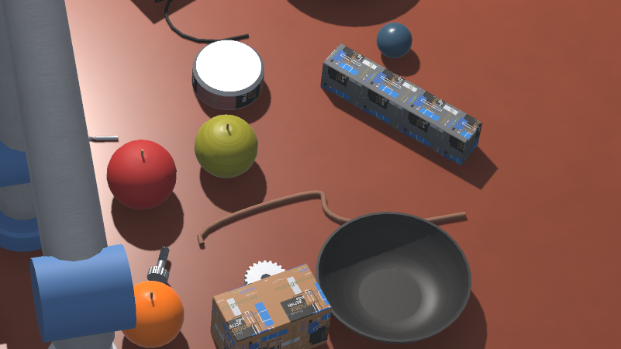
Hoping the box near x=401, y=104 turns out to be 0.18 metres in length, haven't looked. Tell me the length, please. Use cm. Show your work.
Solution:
Depth ≈ 298.5 cm
Endpoints: (324, 61), (476, 146)
Span in pixels = √((476 - 324)² + (146 - 61)²) = 174 px
Focal length ≈ 2560 px
Physical span = depth × span in pixels / focal length = 298.5 × 174 / 2560 = 20.3 cm
